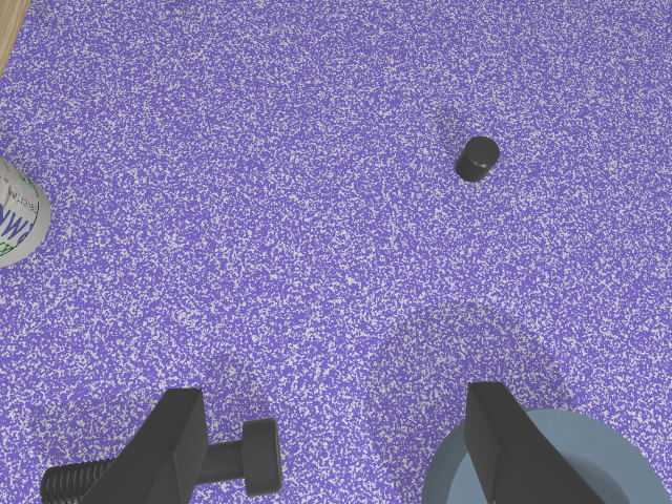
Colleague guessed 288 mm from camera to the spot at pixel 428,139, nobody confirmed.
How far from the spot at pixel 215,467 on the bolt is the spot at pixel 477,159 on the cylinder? 237 mm
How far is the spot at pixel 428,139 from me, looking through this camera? 341 mm
